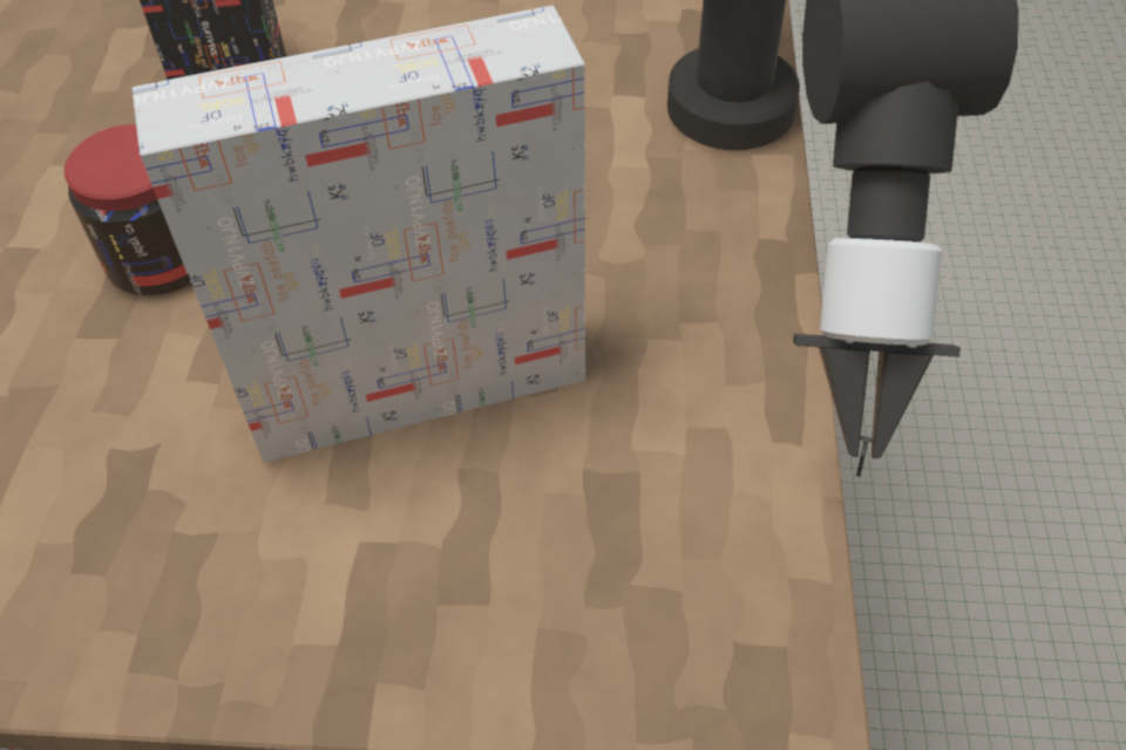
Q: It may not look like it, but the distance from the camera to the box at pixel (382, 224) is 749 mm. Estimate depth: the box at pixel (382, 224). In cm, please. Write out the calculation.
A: Distance from the camera ≈ 74.9 cm (given)
Answer: 74.9 cm
